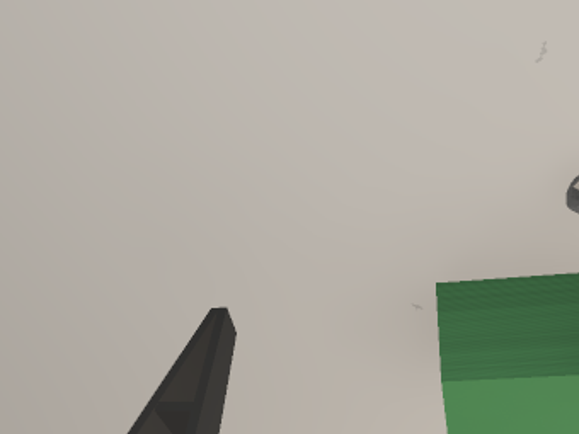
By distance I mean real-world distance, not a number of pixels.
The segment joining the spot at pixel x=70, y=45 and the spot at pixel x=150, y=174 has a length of 0.031 metres.
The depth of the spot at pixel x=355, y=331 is 0.162 metres.
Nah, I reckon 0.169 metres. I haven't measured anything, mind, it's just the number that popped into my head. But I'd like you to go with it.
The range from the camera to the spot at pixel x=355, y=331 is 0.162 metres.
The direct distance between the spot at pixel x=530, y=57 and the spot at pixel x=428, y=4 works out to 0.021 metres.
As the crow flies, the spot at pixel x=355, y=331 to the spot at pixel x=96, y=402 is 0.113 metres.
